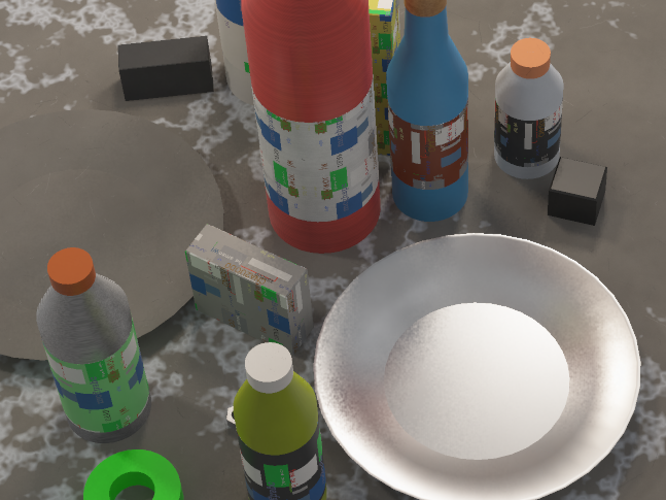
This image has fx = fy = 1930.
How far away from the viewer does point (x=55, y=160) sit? I'd say 1.55 meters.
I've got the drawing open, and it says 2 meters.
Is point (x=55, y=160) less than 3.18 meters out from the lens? Yes
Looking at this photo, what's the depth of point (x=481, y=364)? It's 1.83 meters away.
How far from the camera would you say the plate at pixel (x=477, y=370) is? The depth is 1.82 meters.
